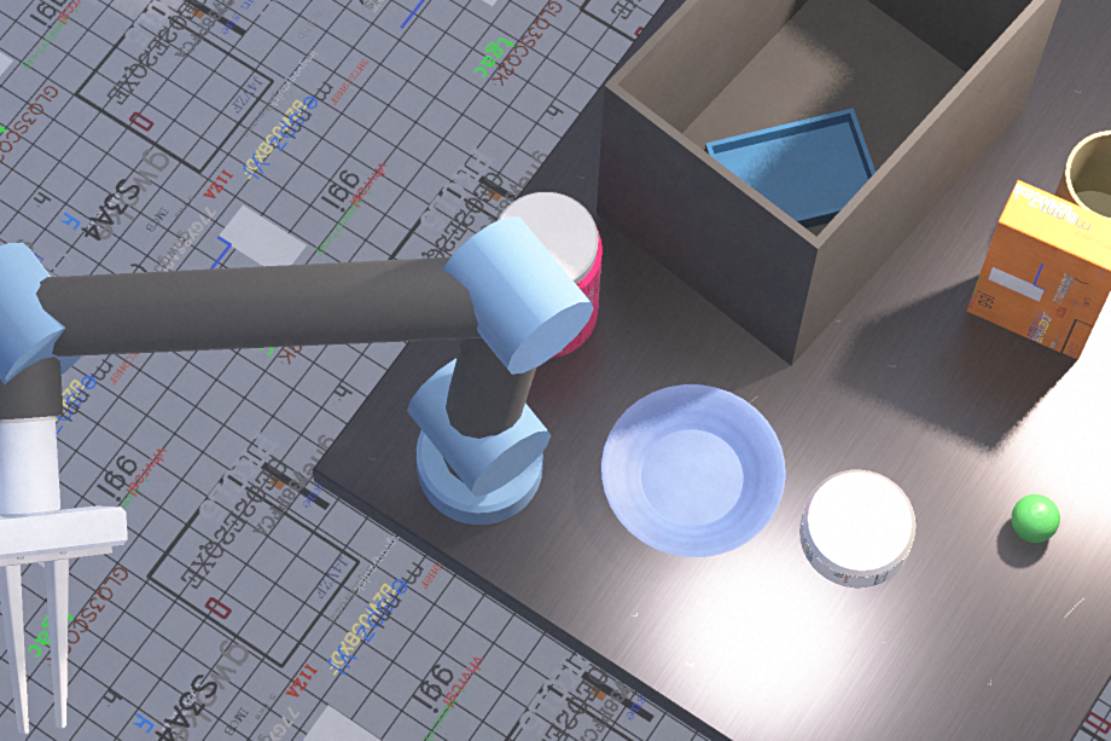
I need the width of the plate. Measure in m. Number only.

0.14

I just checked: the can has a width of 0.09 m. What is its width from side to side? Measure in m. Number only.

0.09

